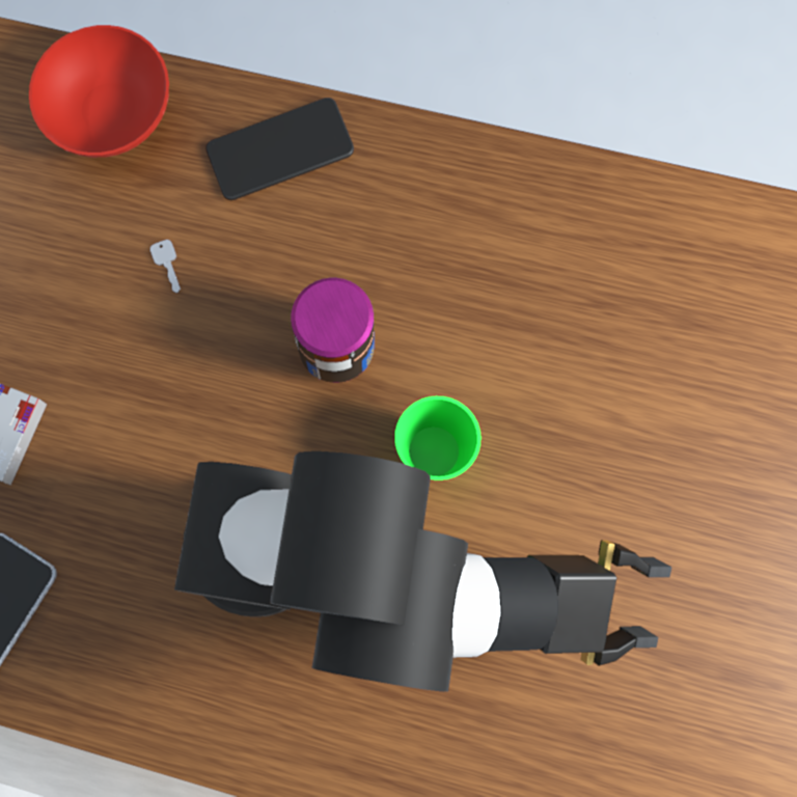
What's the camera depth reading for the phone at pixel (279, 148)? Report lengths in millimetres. 1147
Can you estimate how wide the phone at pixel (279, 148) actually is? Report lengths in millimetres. 70
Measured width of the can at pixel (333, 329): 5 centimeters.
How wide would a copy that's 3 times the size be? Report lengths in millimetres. 150
